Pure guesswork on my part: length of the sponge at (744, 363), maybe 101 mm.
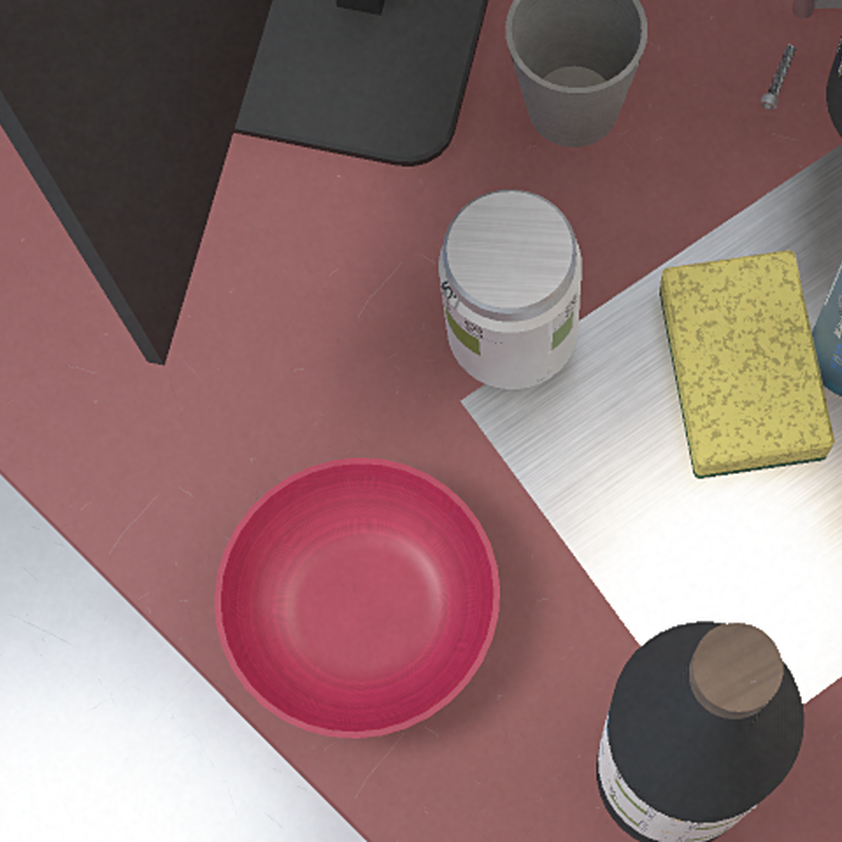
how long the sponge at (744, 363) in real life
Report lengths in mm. around 110 mm
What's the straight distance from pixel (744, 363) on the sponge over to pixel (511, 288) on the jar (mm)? It comes to 144 mm.
